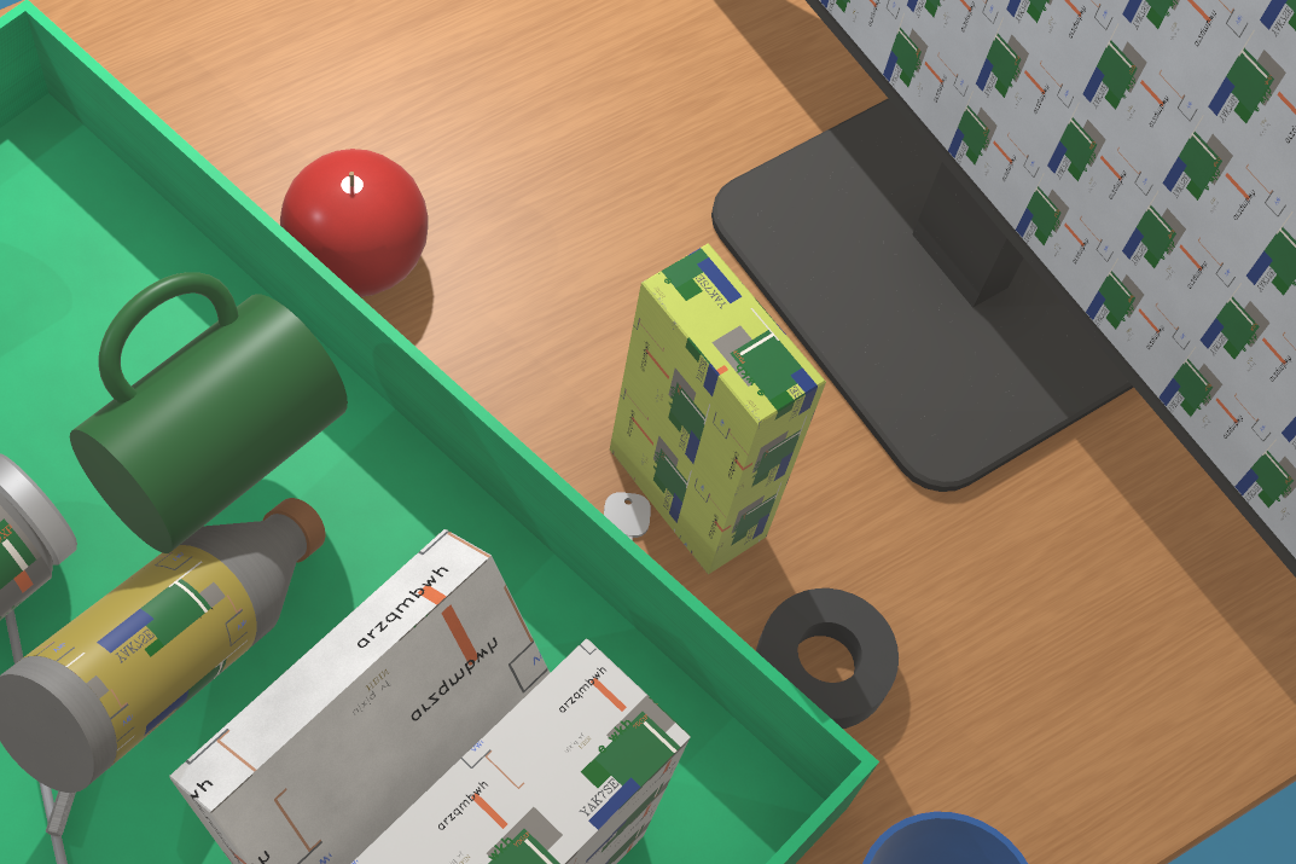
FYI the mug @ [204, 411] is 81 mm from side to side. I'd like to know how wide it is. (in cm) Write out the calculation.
True size = 8.1 cm, as given
There's nothing to calculate: the width is 8.1 cm.
